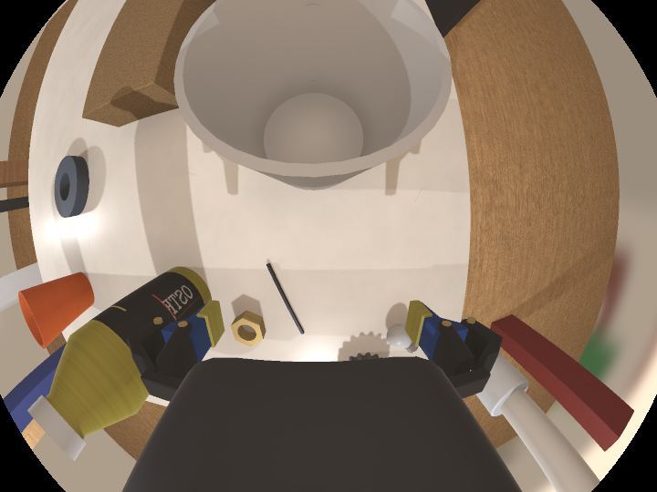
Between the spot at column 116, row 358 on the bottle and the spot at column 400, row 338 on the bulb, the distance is 195 millimeters.
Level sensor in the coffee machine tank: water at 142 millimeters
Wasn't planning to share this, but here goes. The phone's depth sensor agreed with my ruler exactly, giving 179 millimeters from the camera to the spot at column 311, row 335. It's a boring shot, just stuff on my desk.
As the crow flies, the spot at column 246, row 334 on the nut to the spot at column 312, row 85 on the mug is 196 millimeters.
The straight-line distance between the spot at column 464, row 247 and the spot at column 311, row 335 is 153 millimeters.
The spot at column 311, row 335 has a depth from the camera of 179 millimeters.
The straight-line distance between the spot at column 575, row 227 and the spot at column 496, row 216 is 1215 millimeters.
